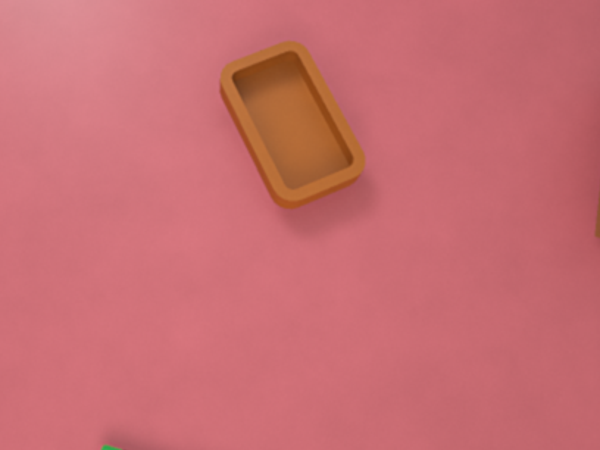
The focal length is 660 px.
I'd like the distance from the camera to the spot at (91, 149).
43 cm
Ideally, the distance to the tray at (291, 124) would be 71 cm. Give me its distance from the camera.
45.3 cm
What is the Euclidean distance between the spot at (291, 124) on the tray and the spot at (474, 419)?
22 cm
